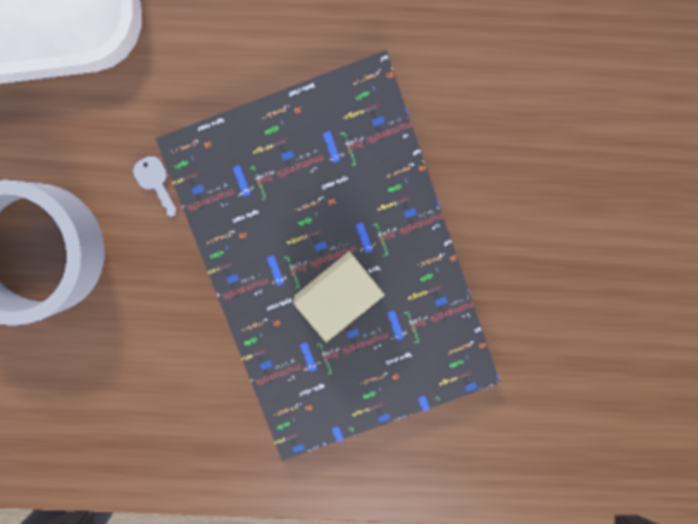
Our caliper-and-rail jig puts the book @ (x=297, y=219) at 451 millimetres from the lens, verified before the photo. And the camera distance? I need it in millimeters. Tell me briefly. Using the given value, 451 millimetres.
